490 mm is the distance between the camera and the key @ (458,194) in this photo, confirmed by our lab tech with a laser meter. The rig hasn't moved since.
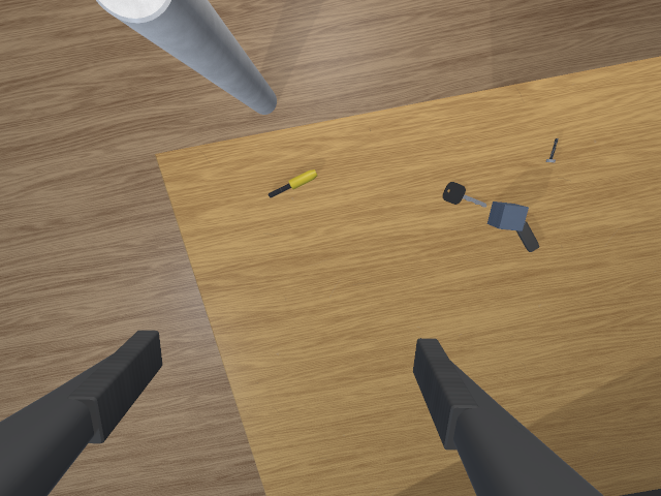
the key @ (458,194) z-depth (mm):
490
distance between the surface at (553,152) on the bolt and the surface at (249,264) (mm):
483
